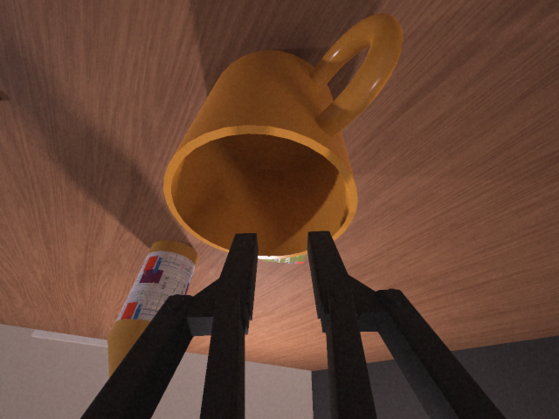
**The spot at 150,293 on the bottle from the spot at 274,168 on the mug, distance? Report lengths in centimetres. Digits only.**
18

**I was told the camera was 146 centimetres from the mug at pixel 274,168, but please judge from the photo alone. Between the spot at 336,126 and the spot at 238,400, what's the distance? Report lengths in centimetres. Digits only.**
8.3

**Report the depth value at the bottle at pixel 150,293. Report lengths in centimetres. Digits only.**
23.3

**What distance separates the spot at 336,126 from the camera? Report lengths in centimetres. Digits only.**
8.2

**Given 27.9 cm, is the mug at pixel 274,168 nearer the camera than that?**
yes

